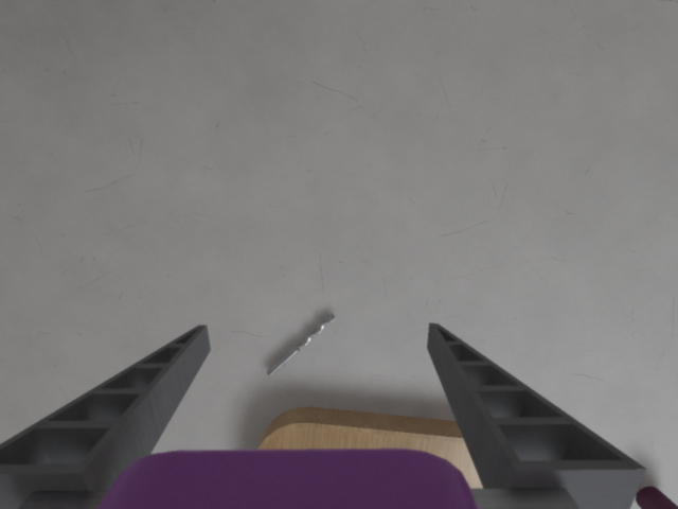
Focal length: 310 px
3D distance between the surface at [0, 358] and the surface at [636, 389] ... 0.51 m.
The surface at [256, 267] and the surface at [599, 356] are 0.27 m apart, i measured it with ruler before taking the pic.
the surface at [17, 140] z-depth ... 0.23 m.
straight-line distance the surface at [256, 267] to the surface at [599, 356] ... 0.27 m.
